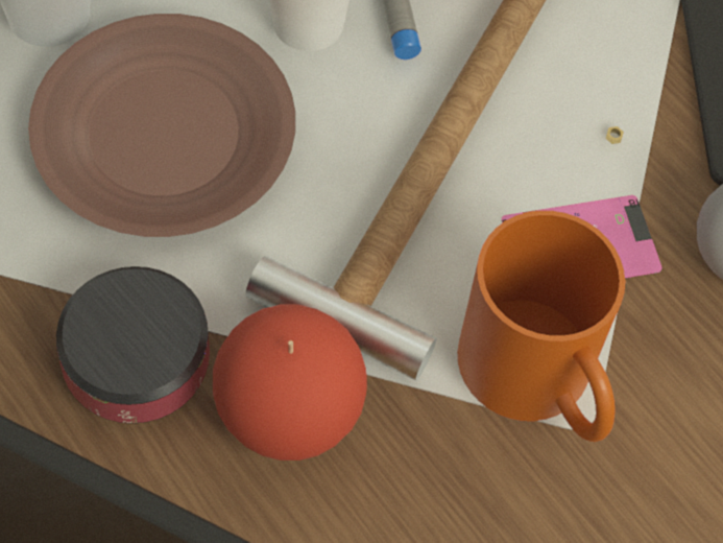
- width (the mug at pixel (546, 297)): 7.4 cm
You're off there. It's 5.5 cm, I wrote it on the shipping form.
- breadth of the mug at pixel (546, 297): 5.5 cm
